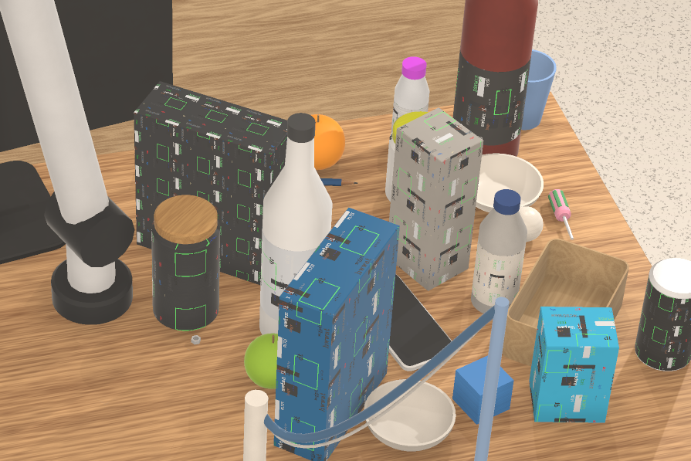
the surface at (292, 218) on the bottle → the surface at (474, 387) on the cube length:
0.27 m
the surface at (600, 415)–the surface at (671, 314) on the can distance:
0.14 m
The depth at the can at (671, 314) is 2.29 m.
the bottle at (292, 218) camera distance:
2.23 m
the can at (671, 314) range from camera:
2.29 m
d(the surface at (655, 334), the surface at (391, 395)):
0.5 m
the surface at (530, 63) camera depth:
2.66 m
